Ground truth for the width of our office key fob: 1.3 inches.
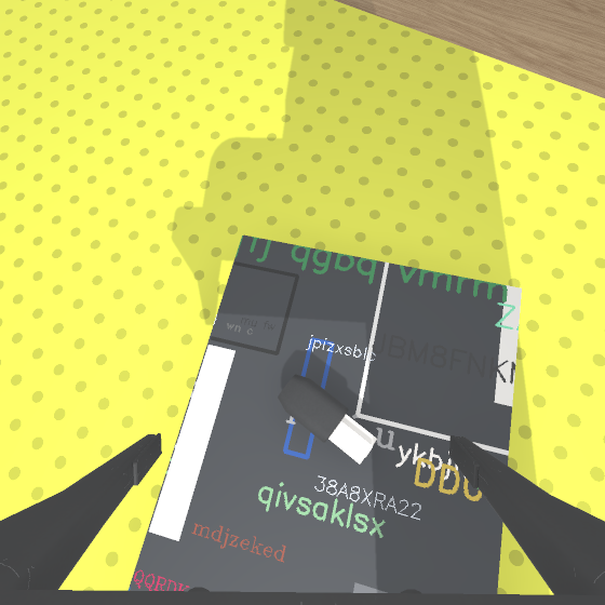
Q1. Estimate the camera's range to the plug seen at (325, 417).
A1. 5.6 inches

